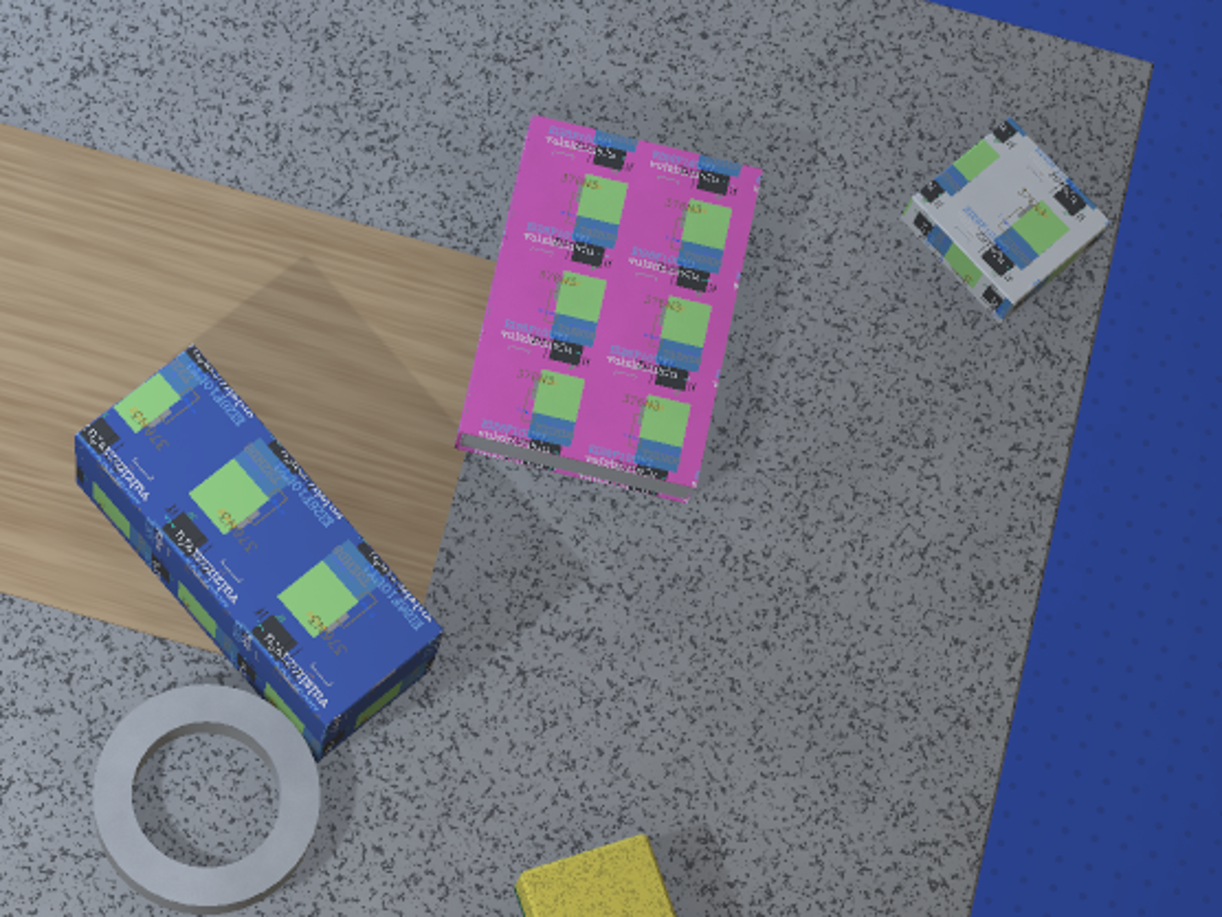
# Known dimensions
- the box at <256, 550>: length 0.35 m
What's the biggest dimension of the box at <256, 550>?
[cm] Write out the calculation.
Actual size ~ 35.0 cm (as stated)
There's nothing to calculate: the length is 35.0 cm.
